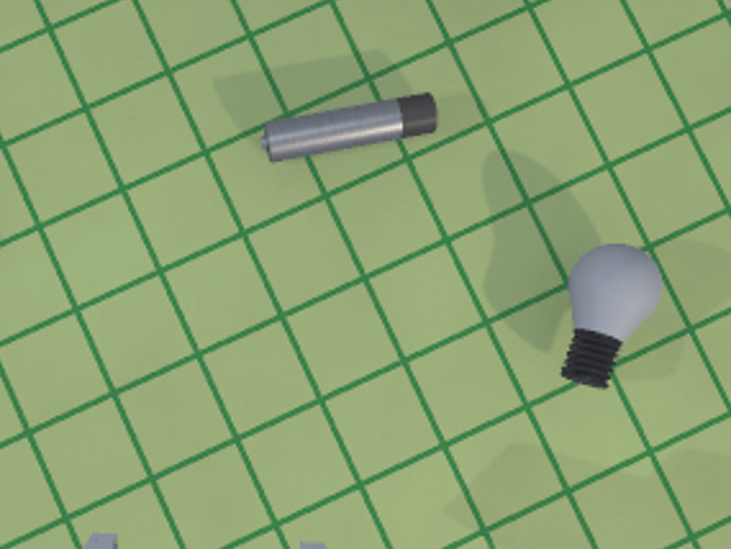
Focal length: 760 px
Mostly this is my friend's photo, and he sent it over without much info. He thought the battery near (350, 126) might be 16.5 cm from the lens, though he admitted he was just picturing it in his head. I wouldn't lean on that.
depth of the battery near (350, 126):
19.8 cm
